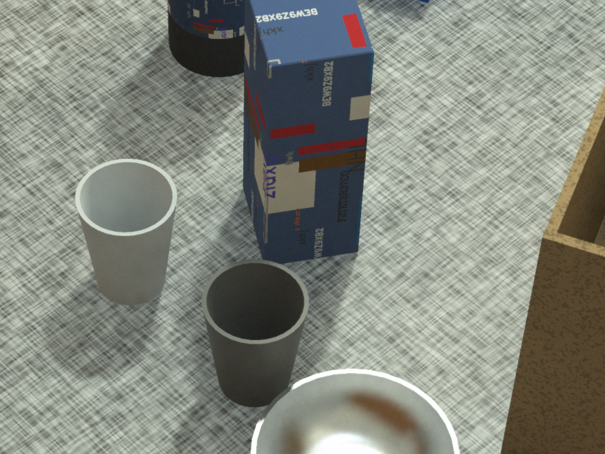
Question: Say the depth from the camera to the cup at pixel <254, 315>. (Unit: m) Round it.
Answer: 1.3 m

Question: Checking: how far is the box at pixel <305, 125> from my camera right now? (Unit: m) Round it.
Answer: 1.3 m

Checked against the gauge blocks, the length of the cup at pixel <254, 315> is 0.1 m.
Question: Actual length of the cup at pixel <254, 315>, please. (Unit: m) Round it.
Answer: 0.1 m

